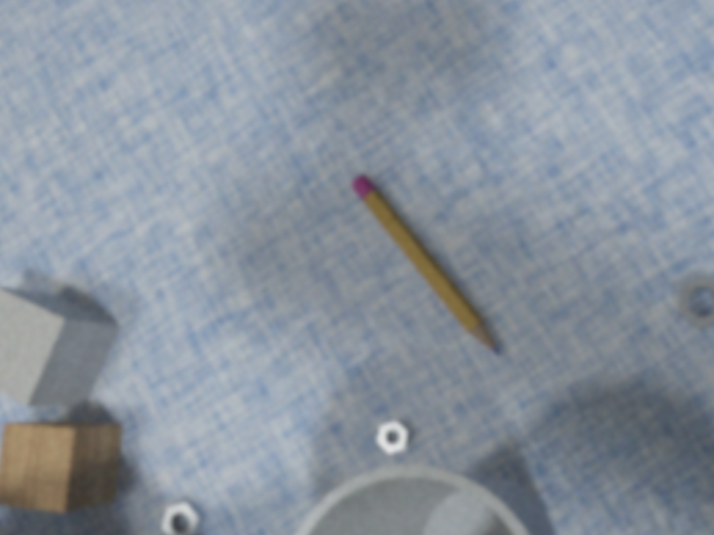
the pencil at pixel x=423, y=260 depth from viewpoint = 336 mm
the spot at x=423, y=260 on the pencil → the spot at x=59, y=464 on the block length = 150 mm
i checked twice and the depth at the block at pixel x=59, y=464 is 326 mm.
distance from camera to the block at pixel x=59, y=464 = 326 mm
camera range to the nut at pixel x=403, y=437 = 309 mm
